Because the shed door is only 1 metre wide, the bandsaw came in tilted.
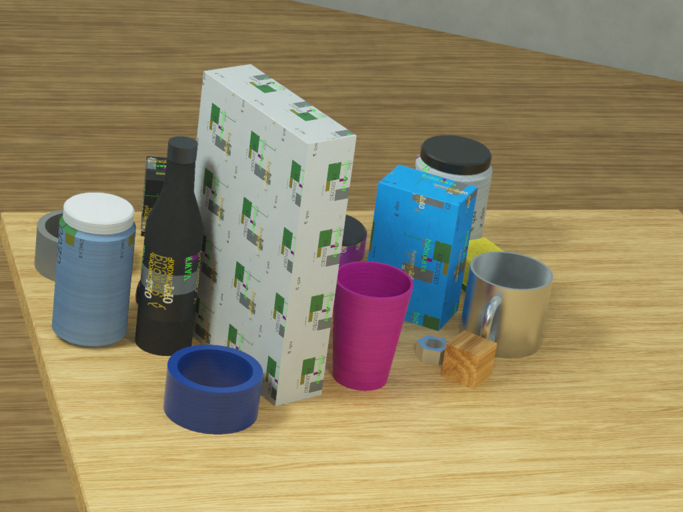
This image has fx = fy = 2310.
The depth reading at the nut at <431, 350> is 2.45 metres.
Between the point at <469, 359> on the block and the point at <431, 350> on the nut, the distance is 0.06 metres.
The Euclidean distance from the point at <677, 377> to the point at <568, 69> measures 2.65 metres.
